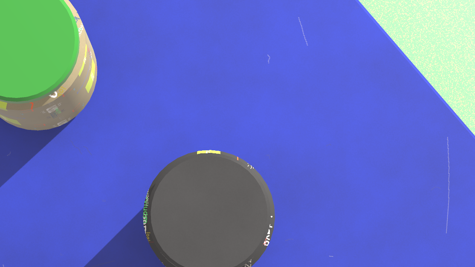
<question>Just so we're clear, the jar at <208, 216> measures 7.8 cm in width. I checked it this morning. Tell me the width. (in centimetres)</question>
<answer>7.8</answer>
